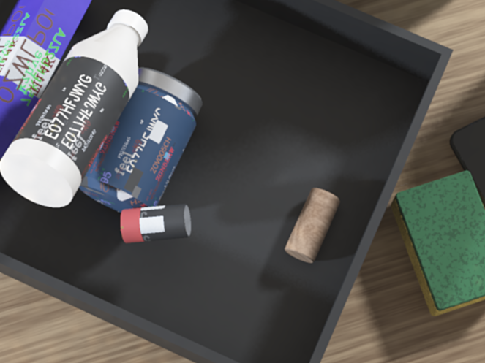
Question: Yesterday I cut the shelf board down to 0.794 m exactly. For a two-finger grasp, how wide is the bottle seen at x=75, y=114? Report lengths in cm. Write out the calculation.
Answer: Depth ≈ 97.3 cm
Edge pixels: (47, 86), (114, 125)
Apparent size = √((114 - 47)² + (125 - 86)²) = 78 px
Focal length ≈ 1300 px
Physical size = depth · apparent size / focal length = 97.3 · 78 / 1300 = 5.8 cm
